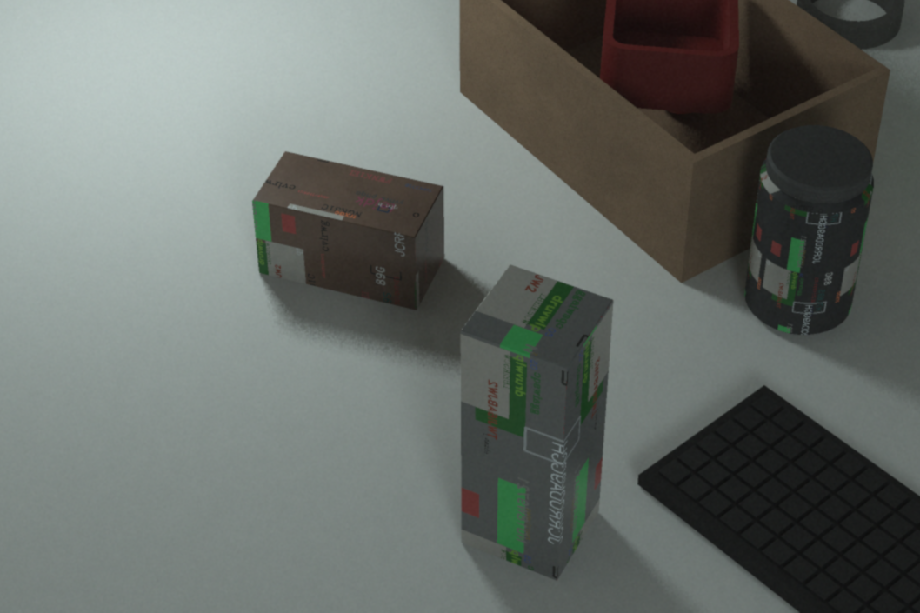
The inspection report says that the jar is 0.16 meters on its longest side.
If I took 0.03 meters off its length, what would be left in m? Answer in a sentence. That comes to 0.13 meters.
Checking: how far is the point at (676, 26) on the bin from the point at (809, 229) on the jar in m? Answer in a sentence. It comes to 0.31 meters.
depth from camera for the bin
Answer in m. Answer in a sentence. It's 1.64 meters away.
